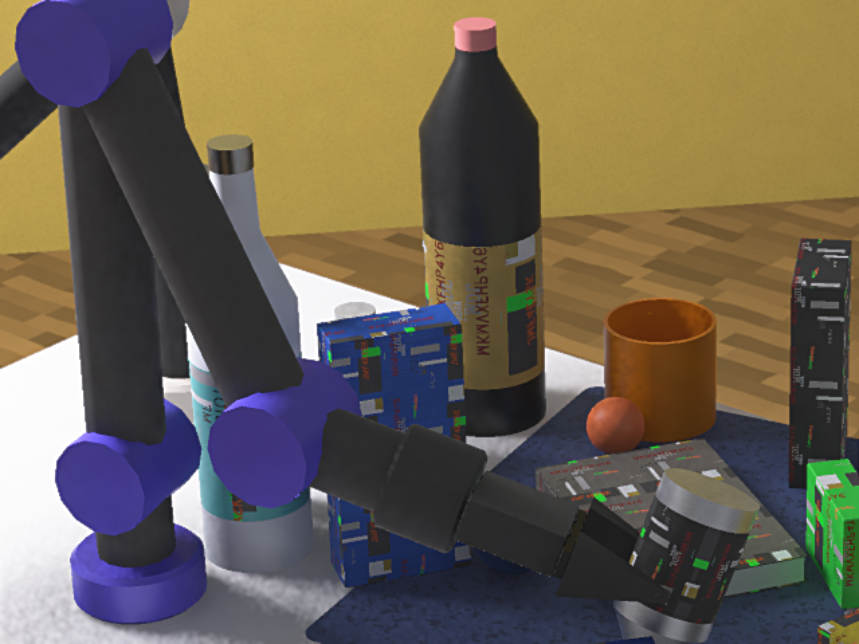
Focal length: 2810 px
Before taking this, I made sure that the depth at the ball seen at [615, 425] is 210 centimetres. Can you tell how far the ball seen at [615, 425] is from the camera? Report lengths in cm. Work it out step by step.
Depth = 210.0 cm (from the question)
So the depth is 210.0 cm.
